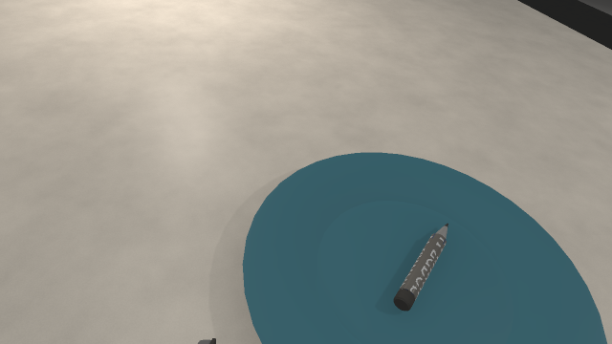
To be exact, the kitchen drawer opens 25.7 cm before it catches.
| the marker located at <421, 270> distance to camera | 26 cm |
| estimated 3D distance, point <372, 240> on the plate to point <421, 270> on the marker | 4.4 cm |
